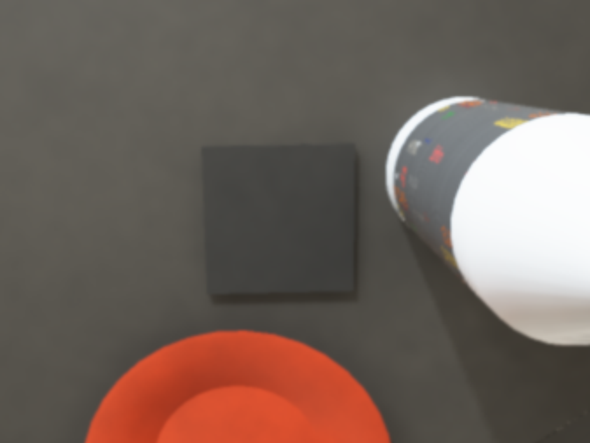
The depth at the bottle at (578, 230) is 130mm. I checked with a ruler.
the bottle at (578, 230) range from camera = 130mm
